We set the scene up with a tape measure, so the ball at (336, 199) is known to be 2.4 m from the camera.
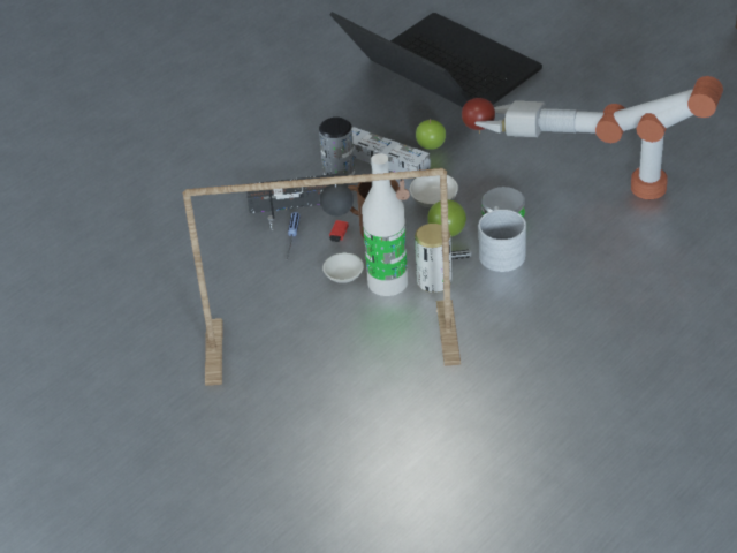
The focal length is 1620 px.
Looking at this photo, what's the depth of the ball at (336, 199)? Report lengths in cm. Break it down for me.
Distance = 240.0 cm (your figure)
Answer: 240.0 cm
